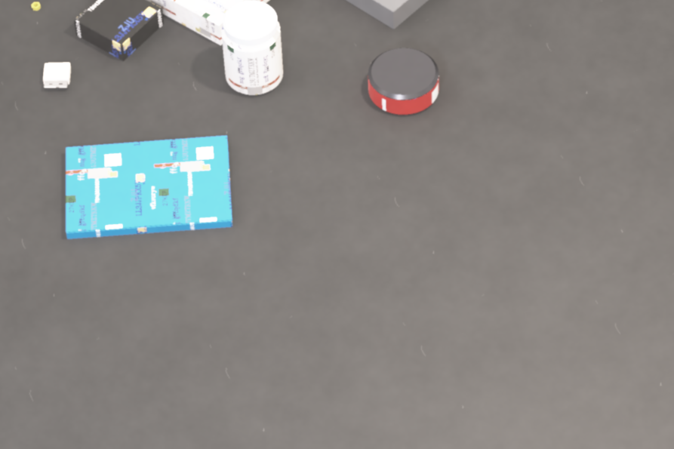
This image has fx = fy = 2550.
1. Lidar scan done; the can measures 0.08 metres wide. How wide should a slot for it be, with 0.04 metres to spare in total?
0.12 metres
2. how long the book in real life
0.18 metres
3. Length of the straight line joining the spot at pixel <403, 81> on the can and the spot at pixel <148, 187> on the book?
0.32 metres
